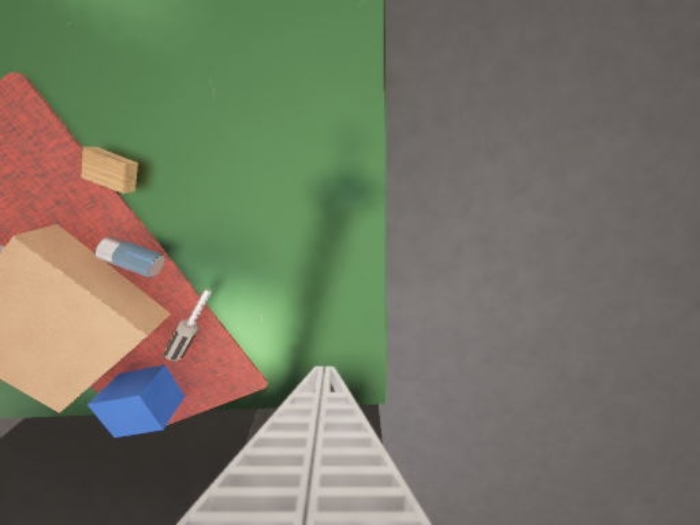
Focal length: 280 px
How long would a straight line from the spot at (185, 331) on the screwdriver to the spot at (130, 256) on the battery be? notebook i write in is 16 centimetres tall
approx. 9.6 centimetres

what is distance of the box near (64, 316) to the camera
approx. 27.6 centimetres

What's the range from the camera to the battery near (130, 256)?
approx. 27 centimetres

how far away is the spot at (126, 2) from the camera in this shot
approx. 21.5 centimetres

